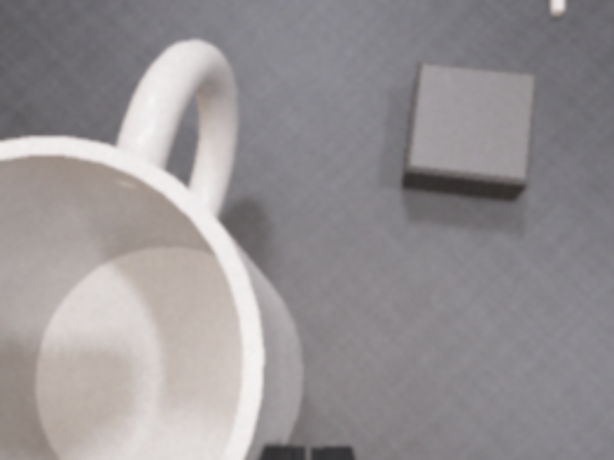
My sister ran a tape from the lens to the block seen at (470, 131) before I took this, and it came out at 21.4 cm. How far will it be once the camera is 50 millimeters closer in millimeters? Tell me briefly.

That would be 164 millimeters.

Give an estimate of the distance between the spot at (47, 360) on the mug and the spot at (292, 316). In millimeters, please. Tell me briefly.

Straight line: 77 millimeters.

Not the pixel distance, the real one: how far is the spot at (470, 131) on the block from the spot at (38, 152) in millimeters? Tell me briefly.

It comes to 125 millimeters.

